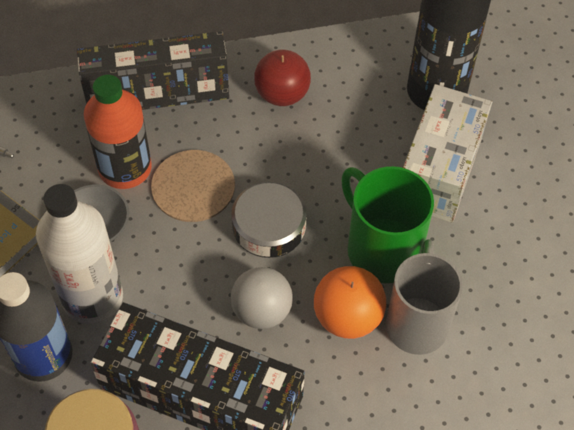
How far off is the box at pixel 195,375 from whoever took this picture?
107 cm
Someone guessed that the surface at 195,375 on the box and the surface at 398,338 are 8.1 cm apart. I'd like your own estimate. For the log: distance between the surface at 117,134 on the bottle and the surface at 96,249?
16.6 cm
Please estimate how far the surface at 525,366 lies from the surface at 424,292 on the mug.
13.4 cm
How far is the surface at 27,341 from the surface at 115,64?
36.6 cm
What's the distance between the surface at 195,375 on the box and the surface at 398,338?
22.8 cm
